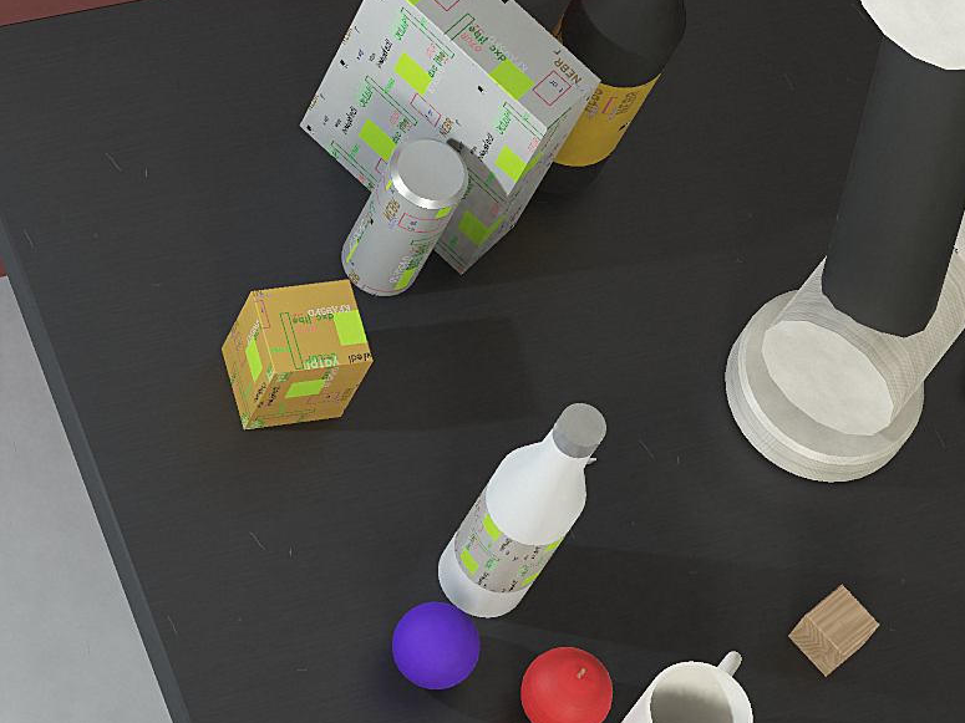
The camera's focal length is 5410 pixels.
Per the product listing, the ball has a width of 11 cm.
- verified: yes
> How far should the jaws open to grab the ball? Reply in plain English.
I'll go with the given 11 cm.
